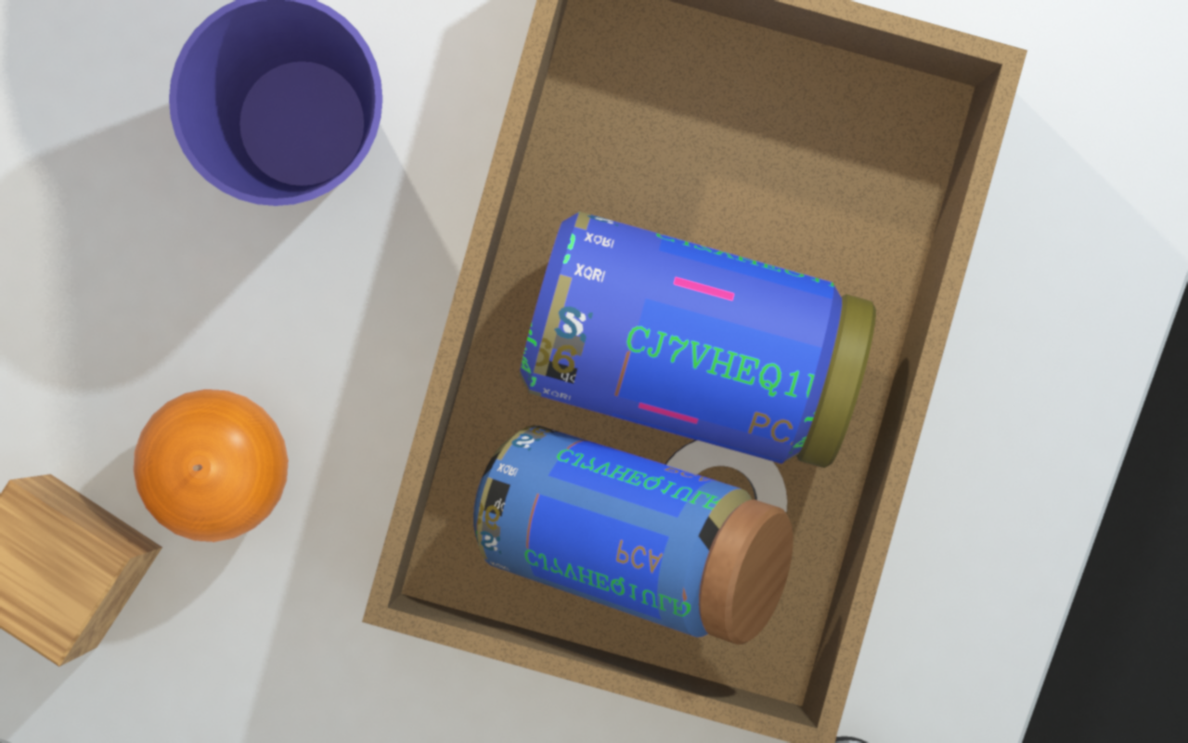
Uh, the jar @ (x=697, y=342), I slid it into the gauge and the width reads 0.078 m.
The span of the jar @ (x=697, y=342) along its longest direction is 0.137 m.
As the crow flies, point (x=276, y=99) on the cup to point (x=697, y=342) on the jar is 0.227 m.
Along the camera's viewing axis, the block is 0.993 m out.
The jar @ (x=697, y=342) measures 0.078 m across.
